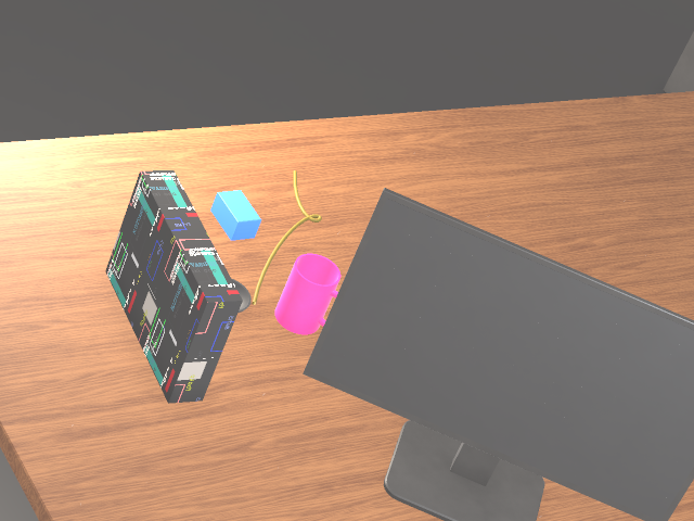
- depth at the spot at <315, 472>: 2.89 metres
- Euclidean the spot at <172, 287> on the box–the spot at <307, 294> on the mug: 0.26 metres
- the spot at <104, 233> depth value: 3.13 metres
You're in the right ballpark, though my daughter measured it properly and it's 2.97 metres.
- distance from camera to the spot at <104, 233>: 2.97 metres
